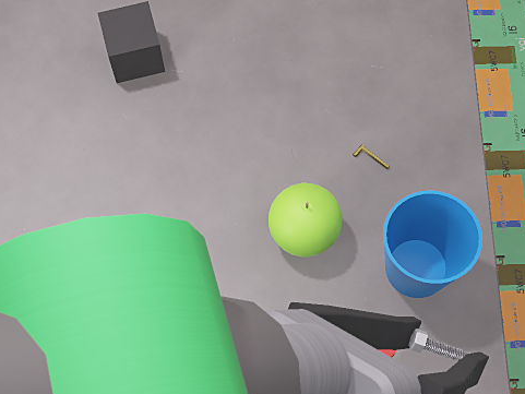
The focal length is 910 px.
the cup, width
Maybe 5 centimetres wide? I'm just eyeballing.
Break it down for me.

Depth ≈ 81.6 cm
Endpoints: (384, 244), (481, 244)
Size in the image = 481 - 384 = 97 px
Real size = depth × size in the image / focal length = 81.6 × 97 / 910 = 8.7 cm
